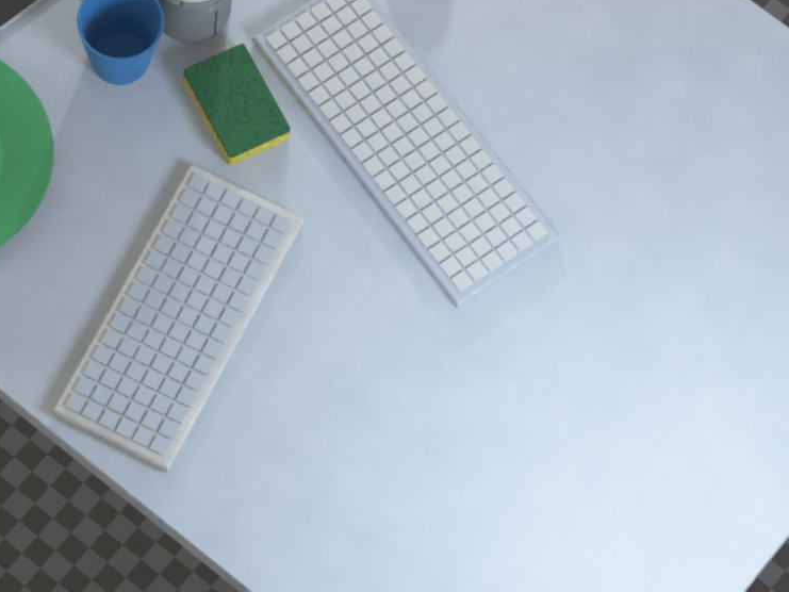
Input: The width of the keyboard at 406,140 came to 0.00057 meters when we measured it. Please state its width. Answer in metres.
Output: That 0.00057 meters doesn't fit this picture. I'd estimate 0.13 meters.
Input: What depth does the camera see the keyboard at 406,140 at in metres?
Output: 3.69 meters
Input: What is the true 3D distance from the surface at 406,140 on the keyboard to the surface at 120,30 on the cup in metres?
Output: 0.32 meters
